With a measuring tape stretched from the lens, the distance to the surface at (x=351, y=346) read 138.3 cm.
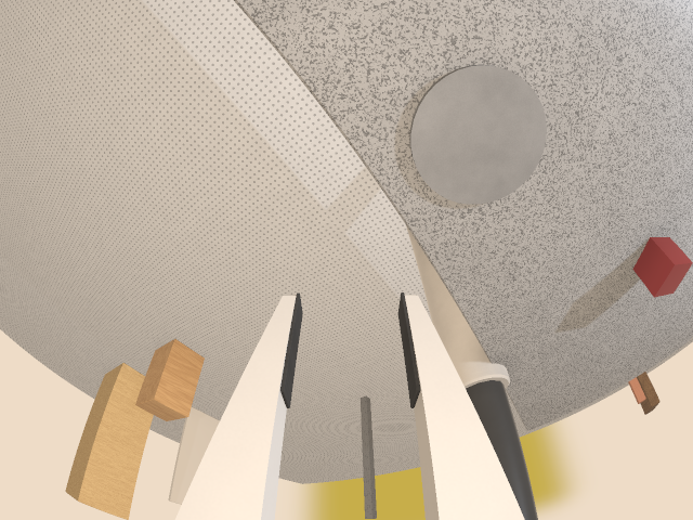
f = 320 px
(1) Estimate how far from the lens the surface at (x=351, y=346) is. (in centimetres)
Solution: 138.3 cm
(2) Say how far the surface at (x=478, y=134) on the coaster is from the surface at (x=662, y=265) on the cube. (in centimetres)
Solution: 21 cm
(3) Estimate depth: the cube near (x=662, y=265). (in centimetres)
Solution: 17.1 cm
